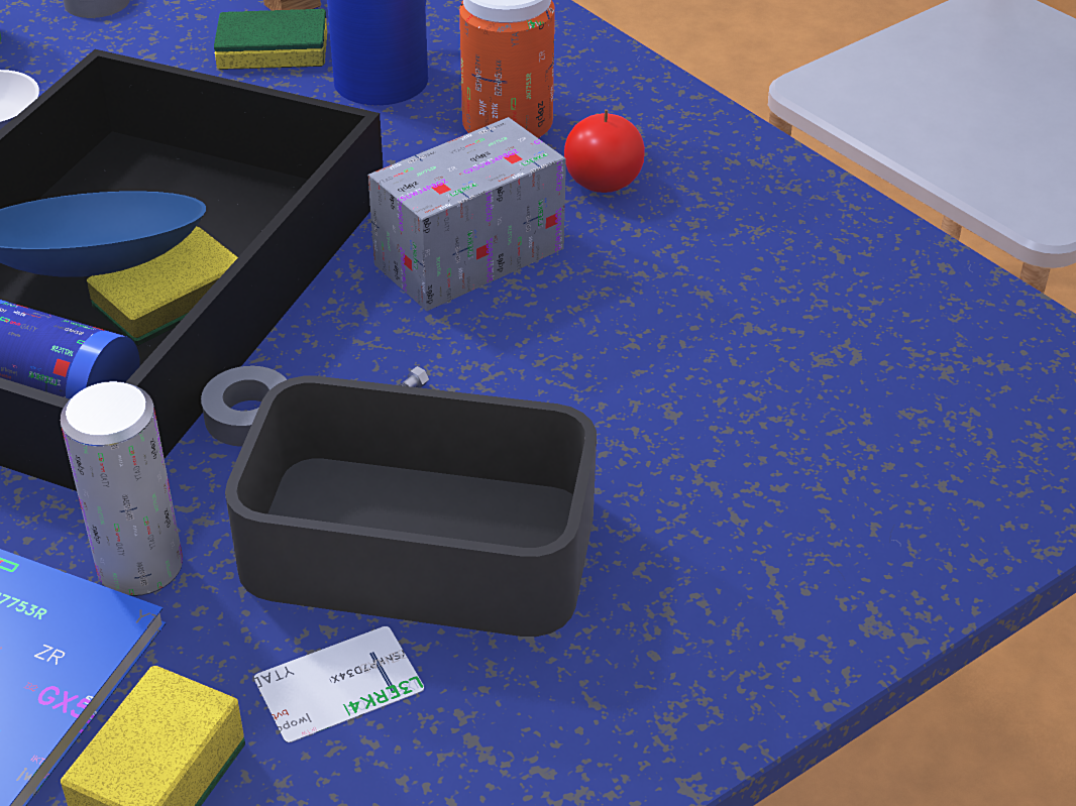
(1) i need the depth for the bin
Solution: 1089 mm.
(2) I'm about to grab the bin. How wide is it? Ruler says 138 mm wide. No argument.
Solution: 138 mm.
